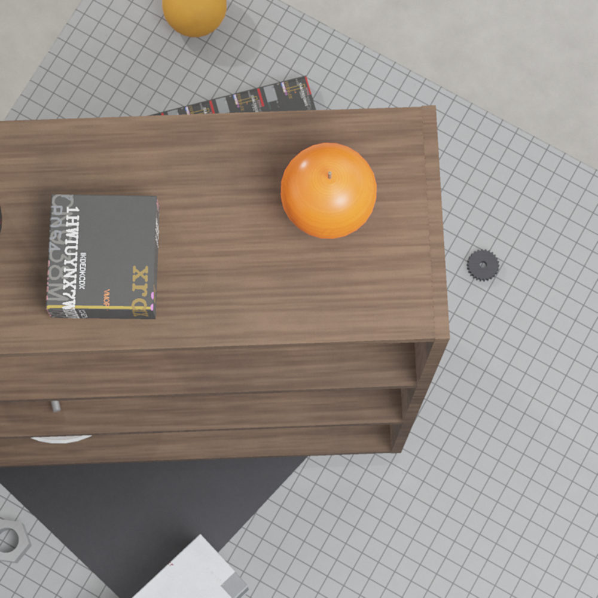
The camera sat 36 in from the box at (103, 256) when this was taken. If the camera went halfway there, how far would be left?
18 in.
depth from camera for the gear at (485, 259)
Around 53.4 in.
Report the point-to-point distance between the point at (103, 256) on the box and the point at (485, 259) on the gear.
Around 20 in.
